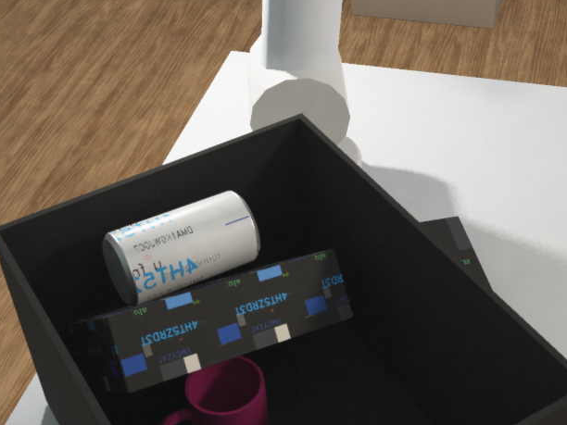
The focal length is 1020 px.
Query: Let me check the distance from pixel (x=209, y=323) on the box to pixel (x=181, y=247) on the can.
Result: About 7.1 cm.
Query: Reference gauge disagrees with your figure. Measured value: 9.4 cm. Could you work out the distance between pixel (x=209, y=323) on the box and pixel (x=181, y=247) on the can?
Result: 9.4 cm.
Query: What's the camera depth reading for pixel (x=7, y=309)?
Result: About 273.2 cm.
